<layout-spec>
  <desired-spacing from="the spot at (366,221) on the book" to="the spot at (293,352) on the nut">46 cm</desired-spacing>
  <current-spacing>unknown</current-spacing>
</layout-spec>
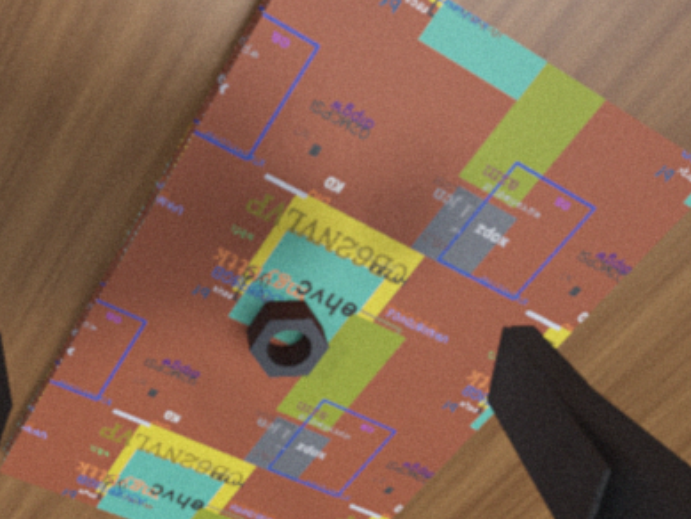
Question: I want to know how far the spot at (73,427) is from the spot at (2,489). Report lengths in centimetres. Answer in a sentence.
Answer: They're about 4.8 cm apart.

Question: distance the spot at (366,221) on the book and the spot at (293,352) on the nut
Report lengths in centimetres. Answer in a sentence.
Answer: It's about 4.4 cm.

